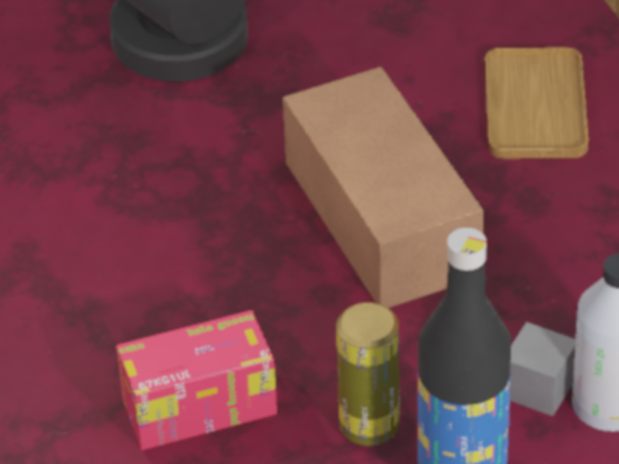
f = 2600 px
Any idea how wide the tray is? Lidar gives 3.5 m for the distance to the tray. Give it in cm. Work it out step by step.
Depth ≈ 350.0 cm (as stated)
Endpoints: (488, 103), (583, 103)
Span in pixels = 583 − 488 = 95 px
Physical span = depth × span in pixels ÷ focal length = 350.0 × 95 ÷ 2600 = 12.8 cm
